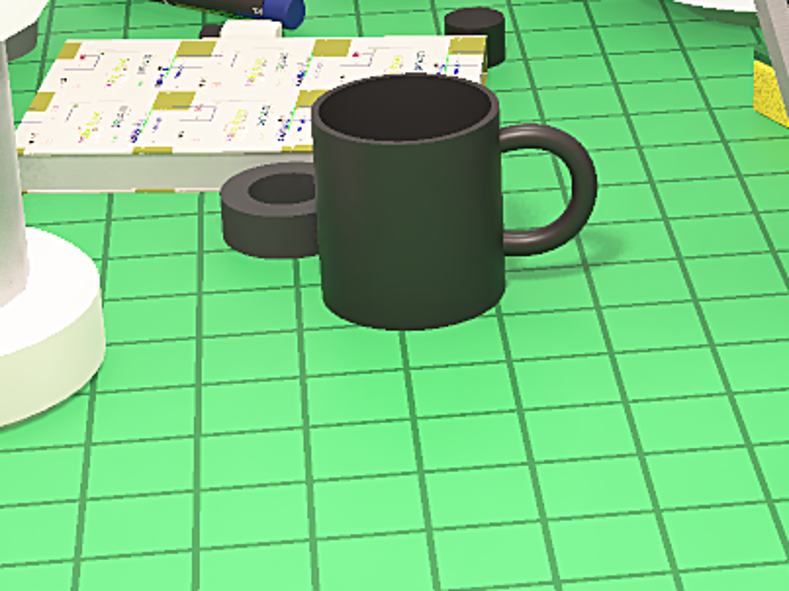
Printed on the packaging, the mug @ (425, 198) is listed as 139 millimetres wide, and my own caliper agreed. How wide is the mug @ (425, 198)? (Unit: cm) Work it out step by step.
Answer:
Real span ≈ 13.9 cm (given)
No estimate is needed, so the answer is 13.9 cm.
